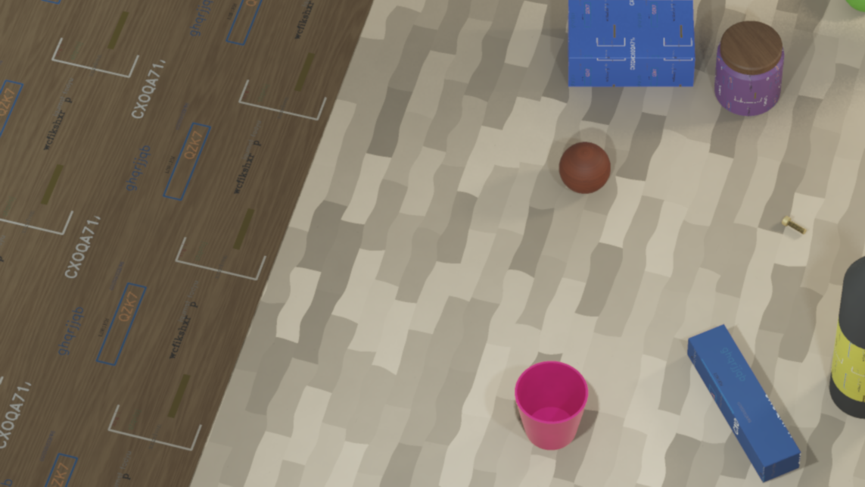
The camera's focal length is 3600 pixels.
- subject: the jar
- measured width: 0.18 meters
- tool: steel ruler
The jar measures 0.18 meters across.
